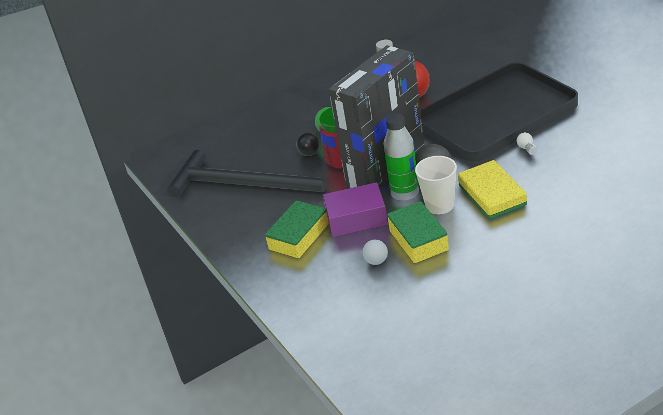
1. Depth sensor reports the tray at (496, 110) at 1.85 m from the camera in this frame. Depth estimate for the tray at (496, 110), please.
1.85 m, going by the figure you gave.
